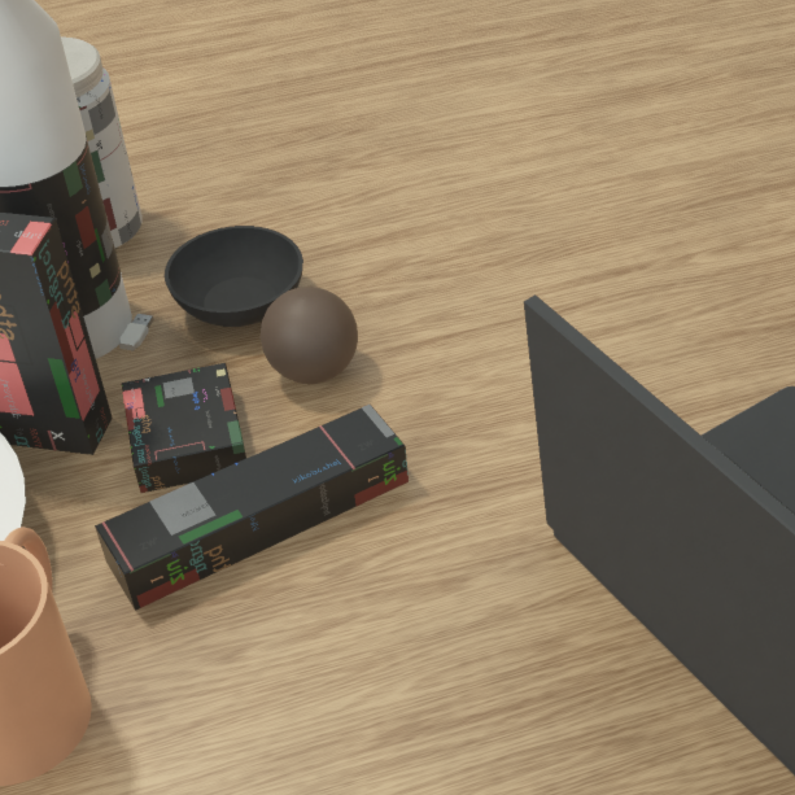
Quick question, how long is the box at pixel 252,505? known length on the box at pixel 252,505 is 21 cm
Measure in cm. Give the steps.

Actual size ≈ 21.0 cm (given)
Answer: 21.0 cm
